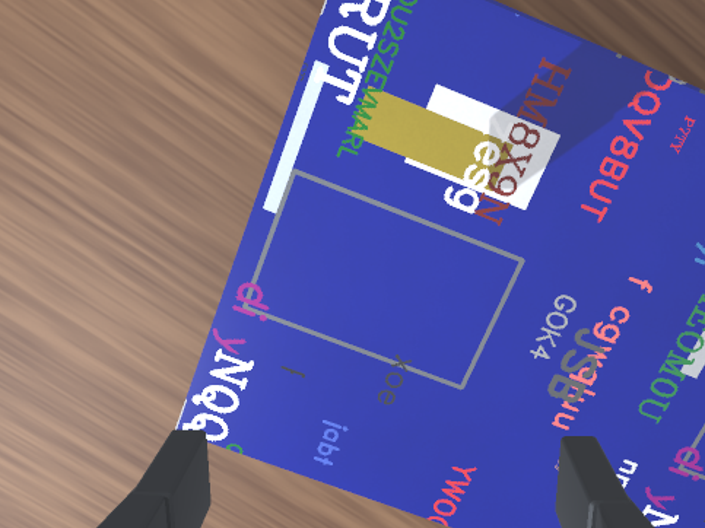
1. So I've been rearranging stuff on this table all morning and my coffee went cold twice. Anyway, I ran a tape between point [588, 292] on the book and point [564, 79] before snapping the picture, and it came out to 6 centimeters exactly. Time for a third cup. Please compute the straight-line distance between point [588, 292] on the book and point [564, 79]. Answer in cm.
6 centimeters
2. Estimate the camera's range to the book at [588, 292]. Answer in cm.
19 centimeters
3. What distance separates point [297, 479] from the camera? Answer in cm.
25 centimeters
